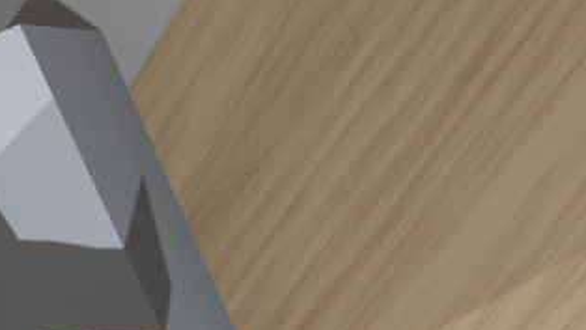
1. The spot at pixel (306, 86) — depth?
8.4 inches
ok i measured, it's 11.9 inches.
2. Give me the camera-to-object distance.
11.9 inches
